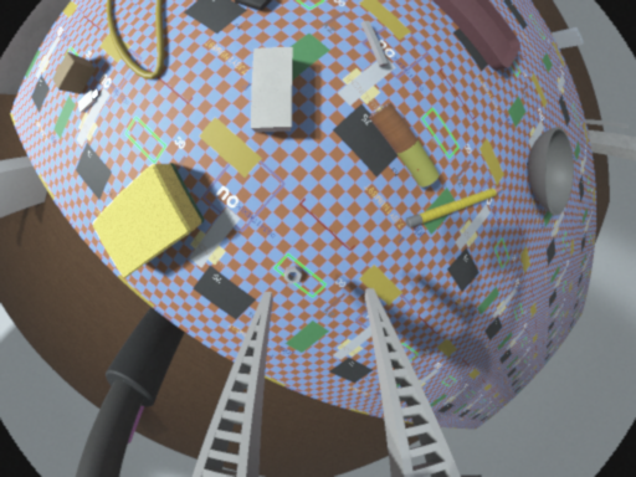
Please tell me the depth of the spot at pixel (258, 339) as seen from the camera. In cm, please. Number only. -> 9.8
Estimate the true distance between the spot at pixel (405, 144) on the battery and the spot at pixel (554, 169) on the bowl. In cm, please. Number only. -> 27.4
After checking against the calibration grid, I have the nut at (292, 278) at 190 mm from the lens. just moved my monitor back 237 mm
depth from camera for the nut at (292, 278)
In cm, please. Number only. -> 19
